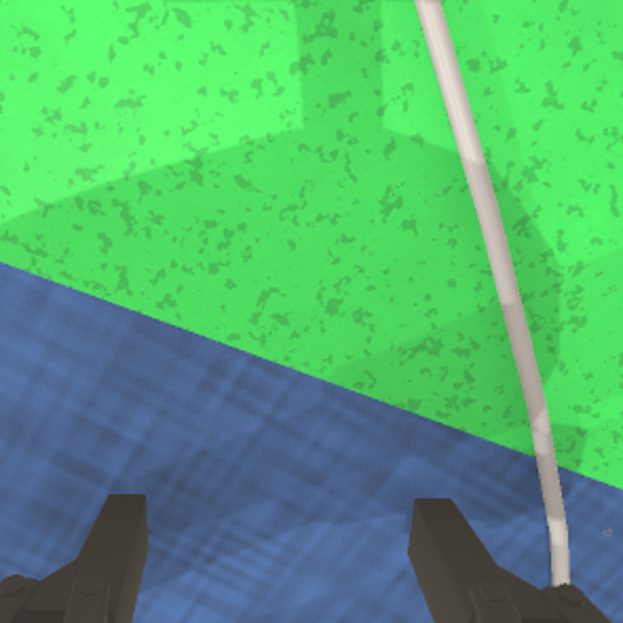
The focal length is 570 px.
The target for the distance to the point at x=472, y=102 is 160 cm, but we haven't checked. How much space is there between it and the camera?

12.2 cm

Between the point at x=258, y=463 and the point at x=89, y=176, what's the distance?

8 cm

